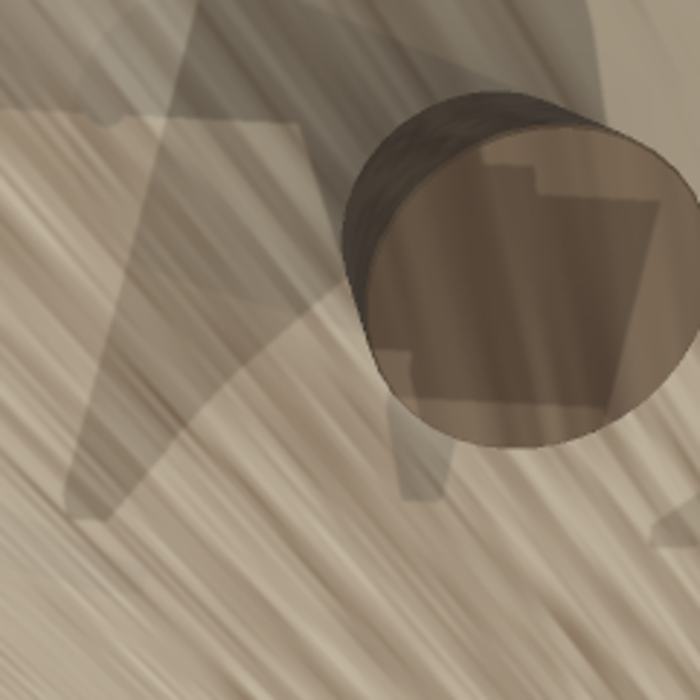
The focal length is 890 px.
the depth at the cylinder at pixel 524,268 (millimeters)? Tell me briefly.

It's roughly 107 mm from the lens.

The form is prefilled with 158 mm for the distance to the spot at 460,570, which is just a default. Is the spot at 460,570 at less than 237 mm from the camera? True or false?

true

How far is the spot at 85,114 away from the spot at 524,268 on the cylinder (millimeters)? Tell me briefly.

Straight line: 64 mm.

